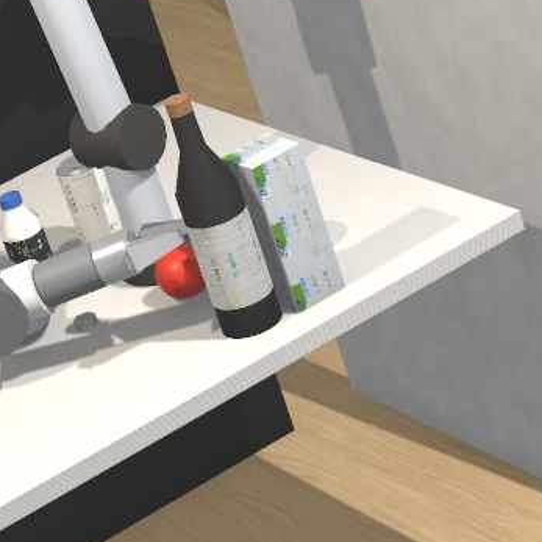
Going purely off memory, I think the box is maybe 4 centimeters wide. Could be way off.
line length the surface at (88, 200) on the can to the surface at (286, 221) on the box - 43 centimeters.
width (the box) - 8 centimeters.
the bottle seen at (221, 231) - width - 7 centimeters.
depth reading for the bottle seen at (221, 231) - 311 centimeters.
